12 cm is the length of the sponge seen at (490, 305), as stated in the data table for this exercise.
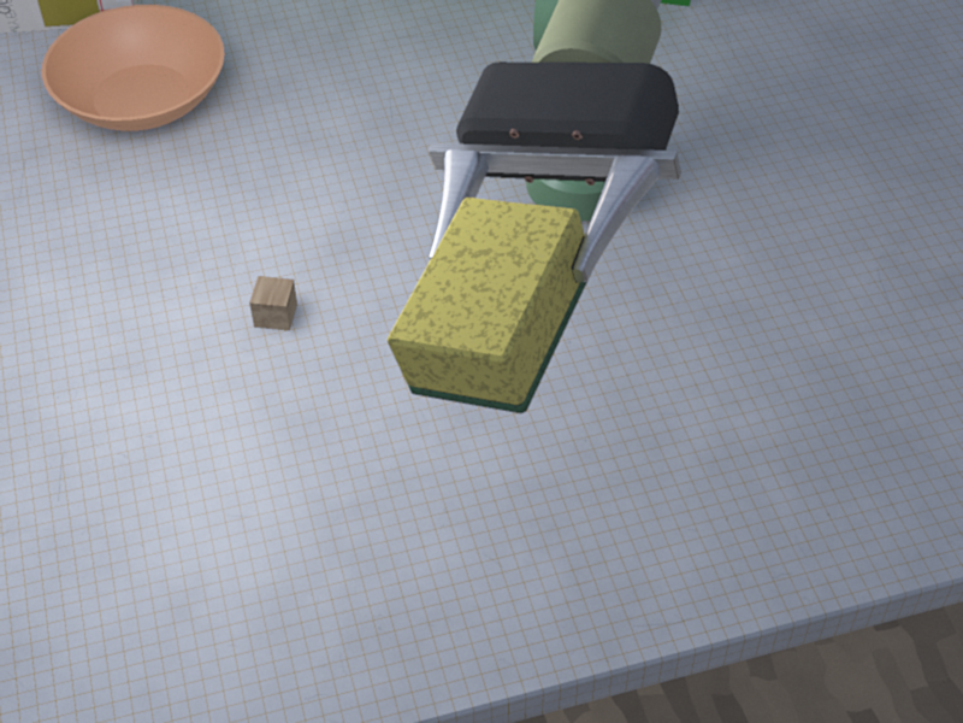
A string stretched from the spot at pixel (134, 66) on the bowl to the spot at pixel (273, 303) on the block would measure 35.8 cm.
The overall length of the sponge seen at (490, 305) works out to 12 cm.
